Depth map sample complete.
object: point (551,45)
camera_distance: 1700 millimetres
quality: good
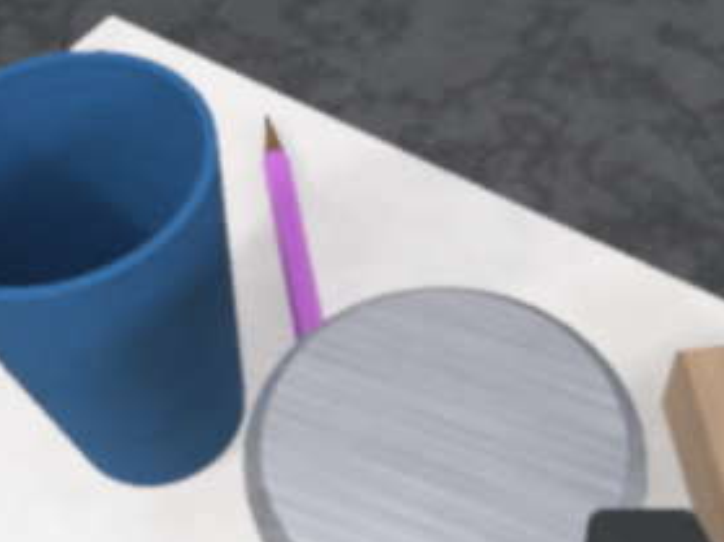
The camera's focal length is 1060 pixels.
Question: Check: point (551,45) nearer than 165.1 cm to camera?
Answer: Nope.

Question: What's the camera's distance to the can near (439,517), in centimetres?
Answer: Approximately 19.2 cm.

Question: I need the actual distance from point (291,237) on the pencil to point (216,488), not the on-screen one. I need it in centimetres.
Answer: Approximately 9.6 cm.

